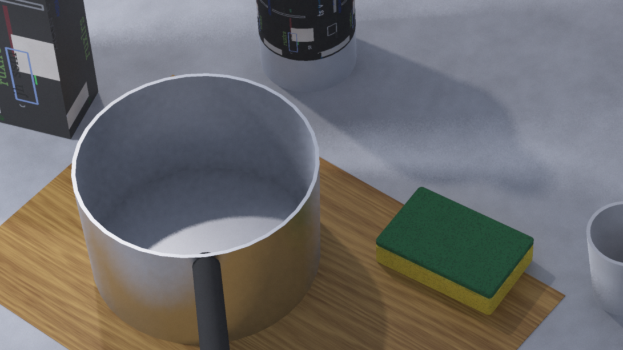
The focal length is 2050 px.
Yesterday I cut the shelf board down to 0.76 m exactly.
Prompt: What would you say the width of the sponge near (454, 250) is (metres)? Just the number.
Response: 0.08

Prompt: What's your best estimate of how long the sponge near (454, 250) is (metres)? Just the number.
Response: 0.11

